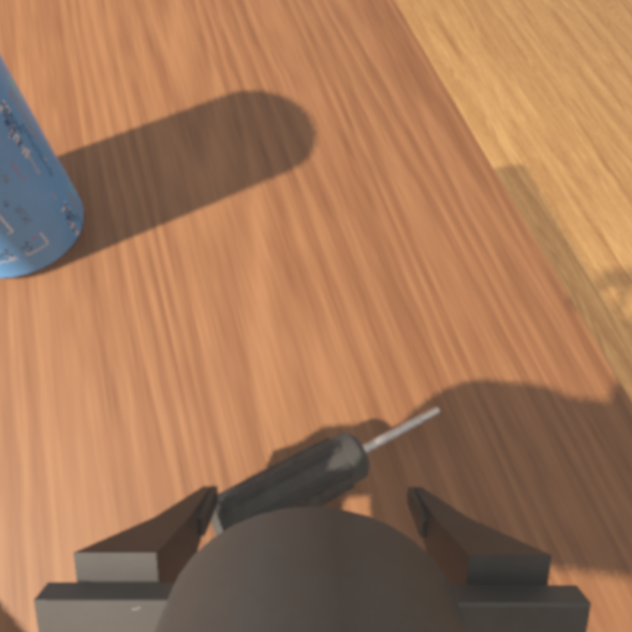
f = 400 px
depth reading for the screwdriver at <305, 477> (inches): 6.1
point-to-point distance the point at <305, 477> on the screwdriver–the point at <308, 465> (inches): 0.2
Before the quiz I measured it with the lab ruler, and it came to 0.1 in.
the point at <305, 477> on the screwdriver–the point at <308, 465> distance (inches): 0.1
